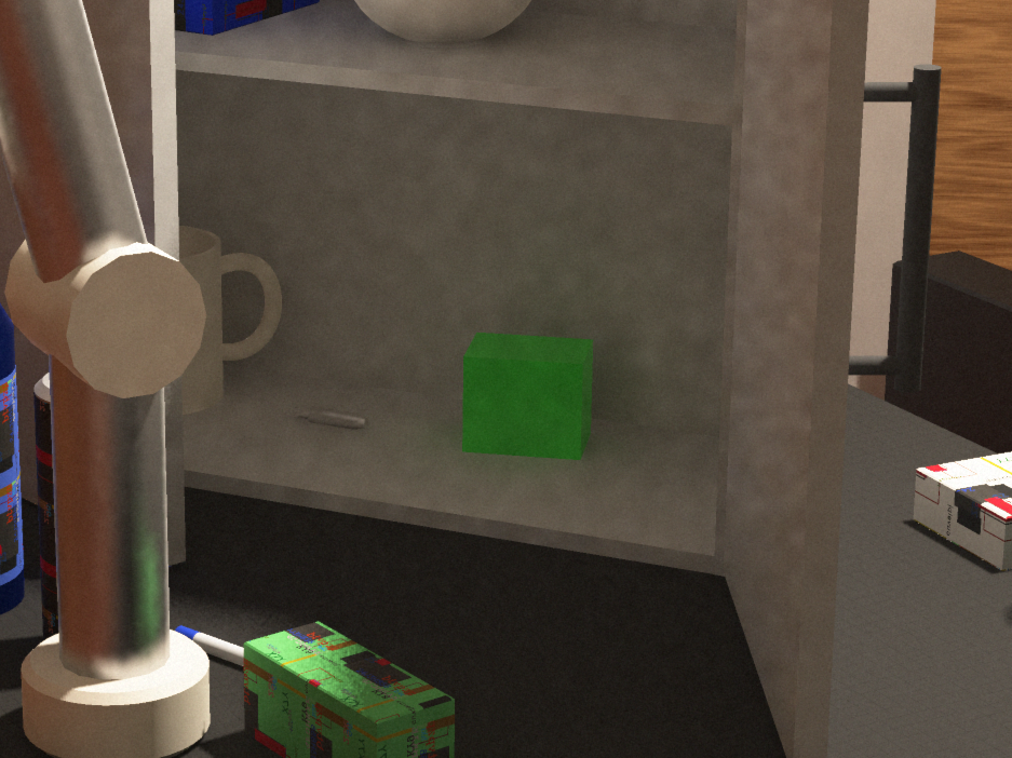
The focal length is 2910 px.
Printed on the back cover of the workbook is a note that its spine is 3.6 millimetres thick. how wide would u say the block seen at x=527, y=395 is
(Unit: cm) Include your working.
Depth ≈ 155.5 cm
Endpoints: (463, 392), (591, 400)
Apparent size = √((591 - 463)² + (400 - 392)²) = 128 px
Real size = depth · apparent size / focal length = 155.5 · 128 / 2910 = 6.8 cm
